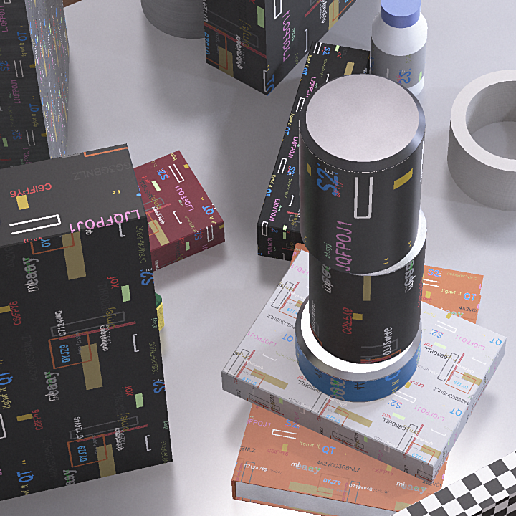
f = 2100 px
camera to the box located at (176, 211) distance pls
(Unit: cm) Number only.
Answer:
153
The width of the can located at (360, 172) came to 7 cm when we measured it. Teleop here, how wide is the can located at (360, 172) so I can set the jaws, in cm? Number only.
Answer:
7
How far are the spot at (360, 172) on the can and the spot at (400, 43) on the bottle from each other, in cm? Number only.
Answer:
38
